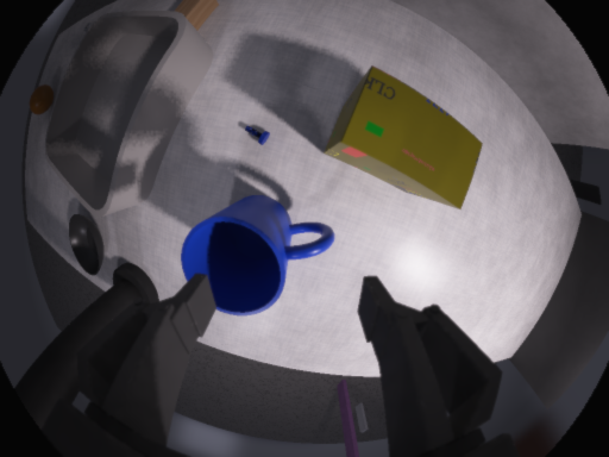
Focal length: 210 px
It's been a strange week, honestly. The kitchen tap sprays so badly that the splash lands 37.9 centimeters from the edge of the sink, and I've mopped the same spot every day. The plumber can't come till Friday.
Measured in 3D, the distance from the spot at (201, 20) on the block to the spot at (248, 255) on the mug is 29.8 centimeters.
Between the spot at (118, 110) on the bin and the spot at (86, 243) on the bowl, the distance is 23 centimeters.
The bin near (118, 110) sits 16.2 centimeters from the camera.
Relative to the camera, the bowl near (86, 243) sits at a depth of 21.2 centimeters.
